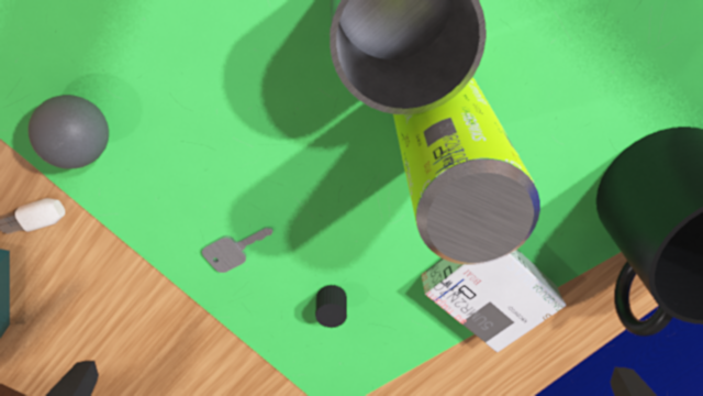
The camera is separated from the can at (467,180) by 0.248 m.
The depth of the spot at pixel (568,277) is 0.444 m.
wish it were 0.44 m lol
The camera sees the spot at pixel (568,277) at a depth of 0.444 m.
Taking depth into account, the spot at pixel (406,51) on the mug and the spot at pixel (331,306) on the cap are 0.182 m apart.
